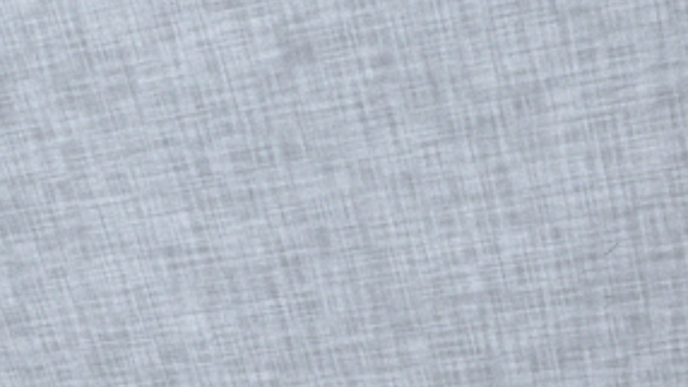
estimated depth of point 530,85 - 33 centimetres.
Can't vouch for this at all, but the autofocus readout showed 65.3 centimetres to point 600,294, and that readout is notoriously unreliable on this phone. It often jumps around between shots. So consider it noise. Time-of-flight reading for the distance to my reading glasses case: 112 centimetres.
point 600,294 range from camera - 34.5 centimetres.
